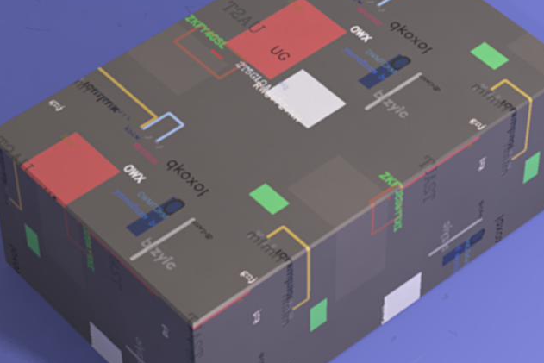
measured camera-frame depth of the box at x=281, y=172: 63.8 centimeters
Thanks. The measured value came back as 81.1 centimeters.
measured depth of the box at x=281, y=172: 81.1 centimeters
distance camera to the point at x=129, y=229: 79.2 centimeters
